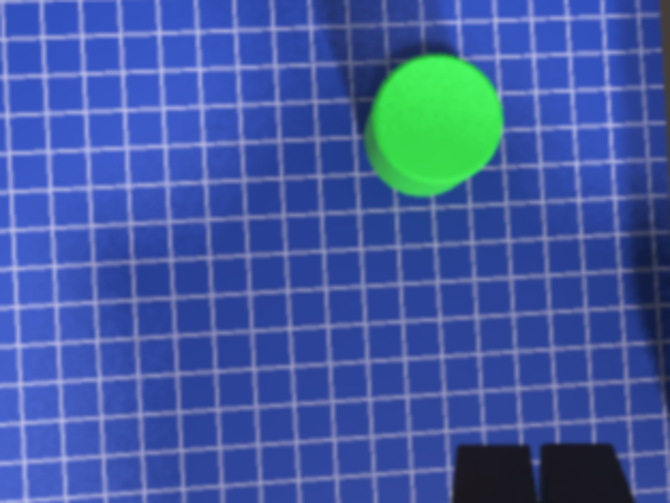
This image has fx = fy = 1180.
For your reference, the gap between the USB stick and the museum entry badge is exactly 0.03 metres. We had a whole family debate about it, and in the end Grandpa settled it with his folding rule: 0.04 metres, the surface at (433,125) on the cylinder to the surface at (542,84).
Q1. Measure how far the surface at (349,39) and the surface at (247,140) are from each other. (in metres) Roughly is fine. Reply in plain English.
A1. Measured point to point, the surface at (349,39) and the surface at (247,140) are 0.03 metres apart.

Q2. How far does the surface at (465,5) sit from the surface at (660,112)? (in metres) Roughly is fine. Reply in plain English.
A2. Going straight from the surface at (660,112) to the surface at (465,5) covers 0.04 metres.

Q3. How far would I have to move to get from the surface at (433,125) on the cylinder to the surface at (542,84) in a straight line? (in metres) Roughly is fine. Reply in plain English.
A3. The straight-line distance between the surface at (433,125) on the cylinder and the surface at (542,84) is 0.04 metres.

